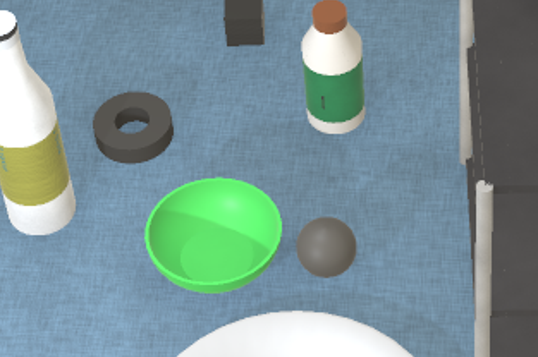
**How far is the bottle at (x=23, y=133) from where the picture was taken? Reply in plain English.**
About 1.56 meters from the camera.

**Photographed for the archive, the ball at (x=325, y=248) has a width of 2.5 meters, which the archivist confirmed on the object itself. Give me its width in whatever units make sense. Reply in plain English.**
That 2.5 meters doesn't fit this picture. I'd estimate 0.05 meters.

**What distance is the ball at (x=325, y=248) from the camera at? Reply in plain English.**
1.57 meters from the camera.

